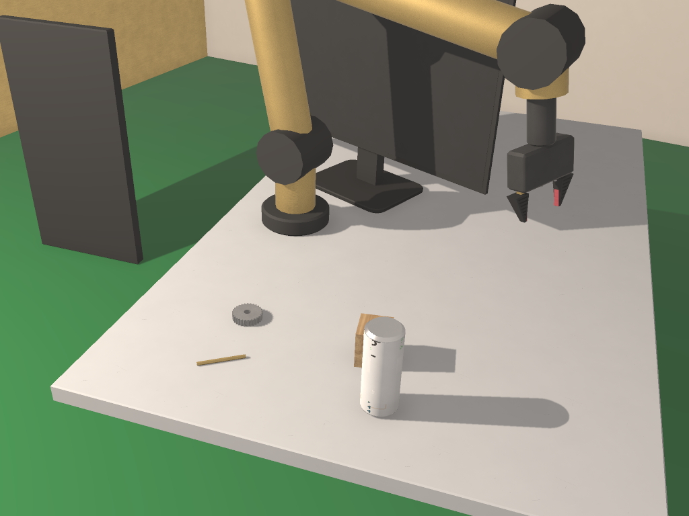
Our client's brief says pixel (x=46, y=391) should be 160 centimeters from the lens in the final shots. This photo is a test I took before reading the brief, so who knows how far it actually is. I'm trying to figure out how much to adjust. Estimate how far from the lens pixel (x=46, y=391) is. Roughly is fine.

192 centimeters

